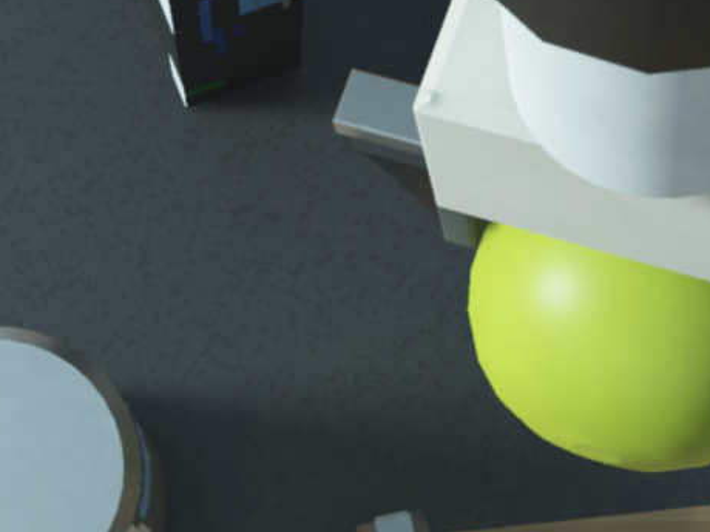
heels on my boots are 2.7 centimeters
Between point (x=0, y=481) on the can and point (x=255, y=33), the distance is 16.3 centimeters.
